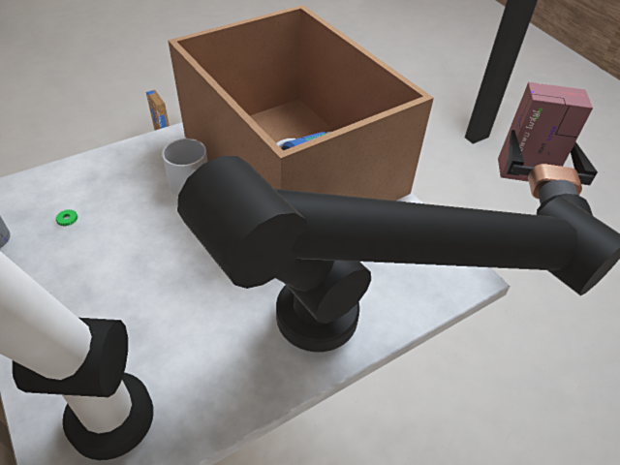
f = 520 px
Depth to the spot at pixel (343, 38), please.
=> about 1000 millimeters
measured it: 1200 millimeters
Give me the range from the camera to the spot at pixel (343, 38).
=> 1200 millimeters
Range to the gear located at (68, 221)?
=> about 1133 millimeters
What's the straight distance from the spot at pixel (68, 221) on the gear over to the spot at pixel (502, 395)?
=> about 1621 millimeters
